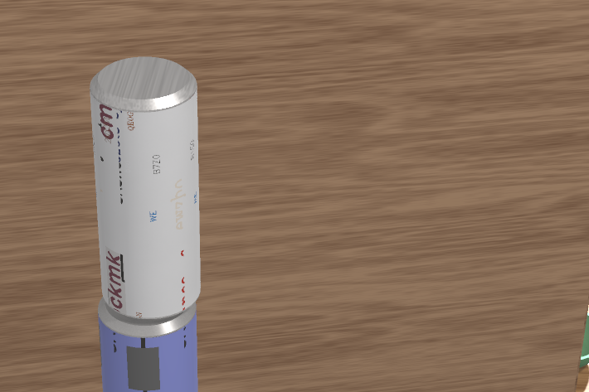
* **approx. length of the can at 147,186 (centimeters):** 14
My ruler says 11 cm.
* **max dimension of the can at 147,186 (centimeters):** 11
